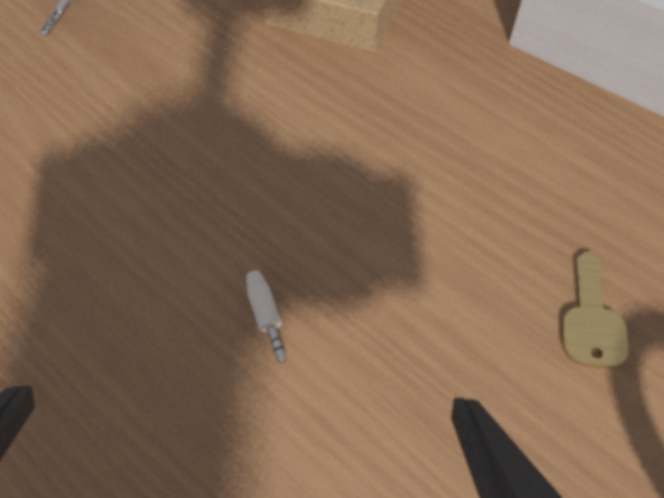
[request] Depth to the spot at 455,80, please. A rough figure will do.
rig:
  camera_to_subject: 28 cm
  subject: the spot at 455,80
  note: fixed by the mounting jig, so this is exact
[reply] 28 cm.
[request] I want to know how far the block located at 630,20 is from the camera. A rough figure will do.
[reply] 24 cm.
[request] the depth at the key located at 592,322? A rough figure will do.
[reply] The depth is 23 cm.
